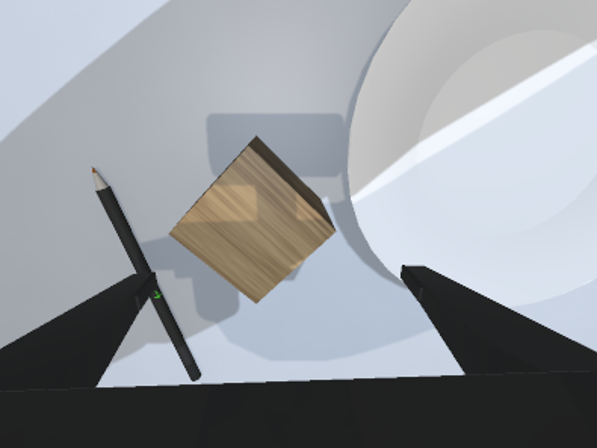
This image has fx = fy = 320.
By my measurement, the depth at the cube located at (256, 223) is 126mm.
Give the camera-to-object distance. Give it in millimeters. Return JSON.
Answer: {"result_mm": 126}
